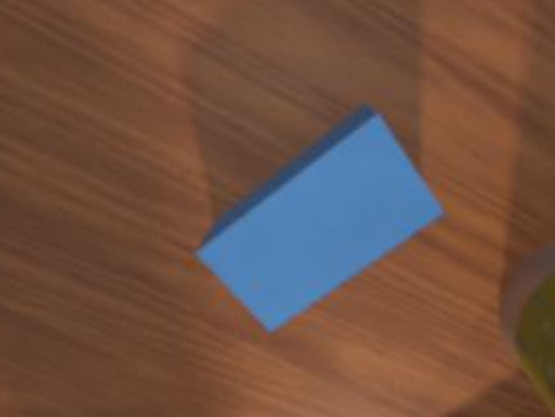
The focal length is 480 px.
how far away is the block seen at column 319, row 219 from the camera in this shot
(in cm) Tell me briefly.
Roughly 12.4 cm.
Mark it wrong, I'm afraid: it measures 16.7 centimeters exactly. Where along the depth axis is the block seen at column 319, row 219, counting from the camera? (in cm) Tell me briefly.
Depth: 16.7 cm.
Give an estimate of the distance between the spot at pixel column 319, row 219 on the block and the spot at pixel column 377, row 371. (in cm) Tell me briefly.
Straight line: 10.3 cm.
